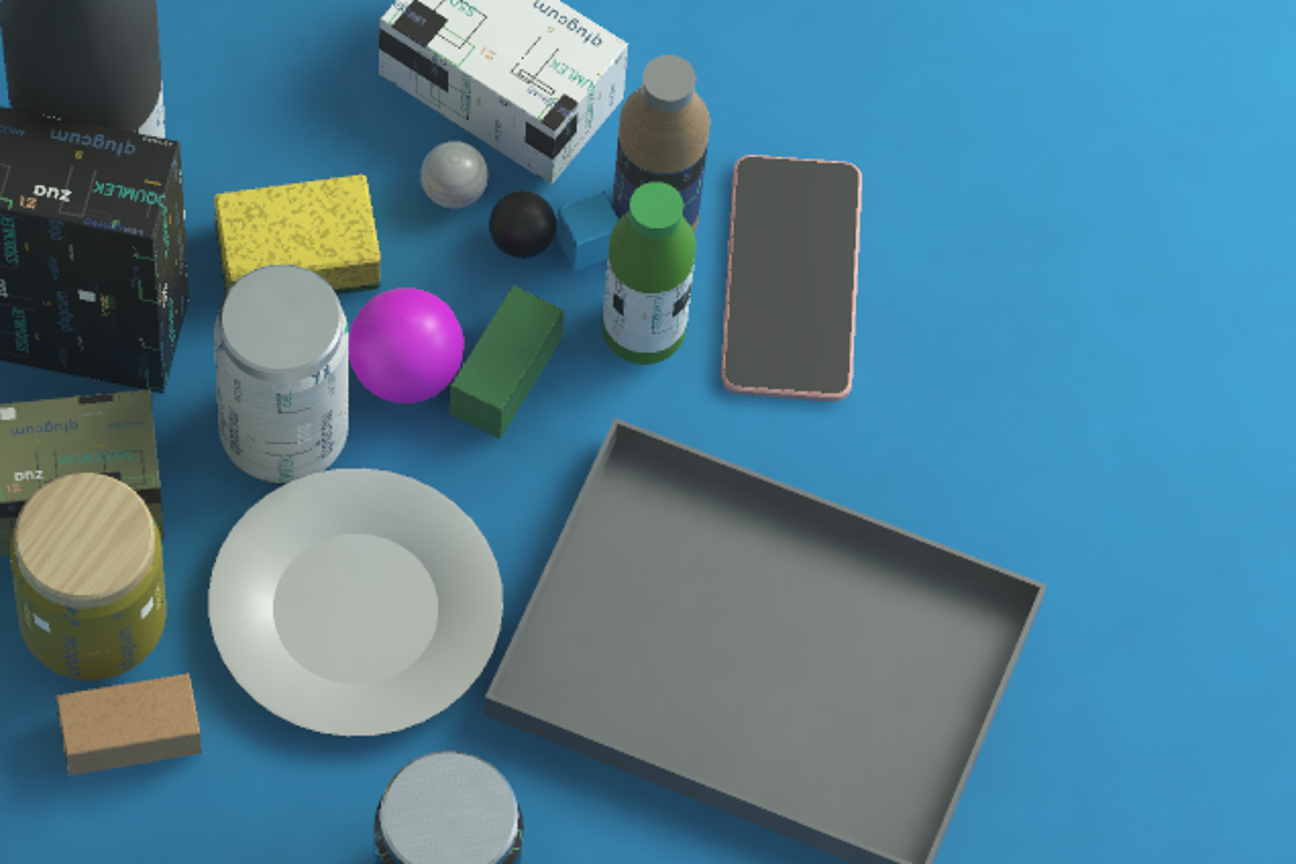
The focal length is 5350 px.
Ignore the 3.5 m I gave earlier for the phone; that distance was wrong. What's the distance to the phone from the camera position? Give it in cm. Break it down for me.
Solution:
Physical size: about 7.5 cm
Opposite edges: (728, 274), (857, 282)
Size in pixels = sqrt((857 - 728)^2 + (282 - 274)^2) = 129 px
Distance = focal length * physical size / size in pixels = 5350 * 7.5 / 129 = 311.0 cm
